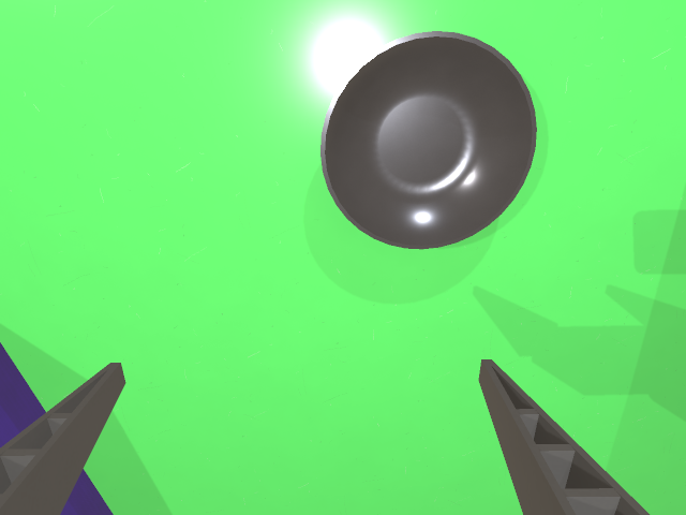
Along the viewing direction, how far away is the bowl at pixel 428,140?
0.344 m

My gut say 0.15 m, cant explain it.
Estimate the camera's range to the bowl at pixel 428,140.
0.344 m

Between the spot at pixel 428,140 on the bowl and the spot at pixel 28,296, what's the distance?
0.338 m

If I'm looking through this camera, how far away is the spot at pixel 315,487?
0.498 m

